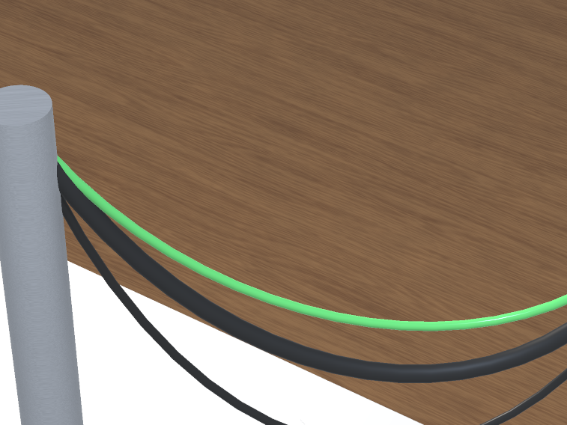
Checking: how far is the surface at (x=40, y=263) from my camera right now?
617 millimeters.

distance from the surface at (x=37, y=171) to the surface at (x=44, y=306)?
59 millimeters.

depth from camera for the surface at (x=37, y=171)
594 millimeters.

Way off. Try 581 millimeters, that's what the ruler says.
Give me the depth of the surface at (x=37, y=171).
581 millimeters.

